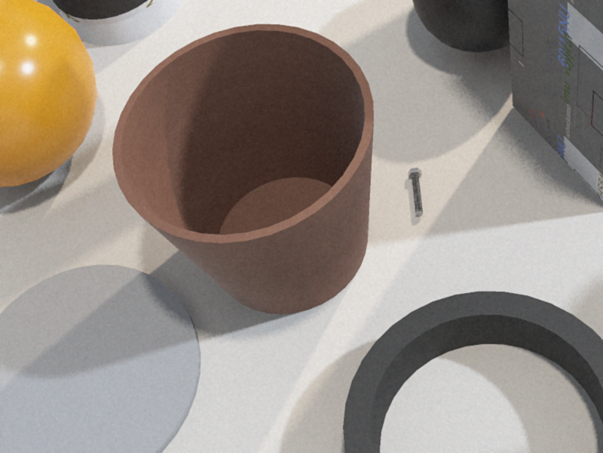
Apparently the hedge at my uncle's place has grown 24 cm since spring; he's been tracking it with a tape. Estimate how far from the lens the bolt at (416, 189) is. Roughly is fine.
Maybe 40 cm.
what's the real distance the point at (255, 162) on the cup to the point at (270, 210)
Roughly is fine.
My estimate is 2 cm.
